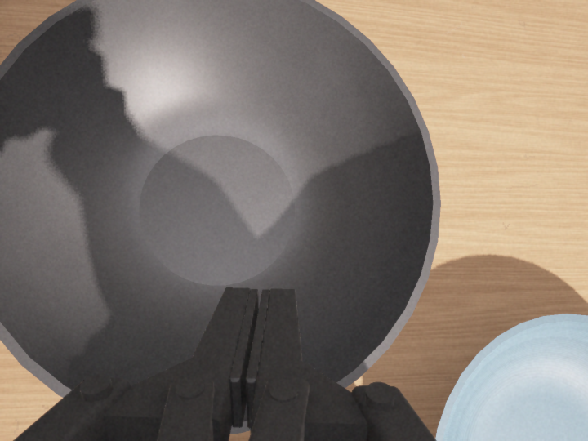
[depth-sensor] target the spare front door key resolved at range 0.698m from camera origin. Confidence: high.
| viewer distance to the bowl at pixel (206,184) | 0.189m |
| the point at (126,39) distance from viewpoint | 0.166m |
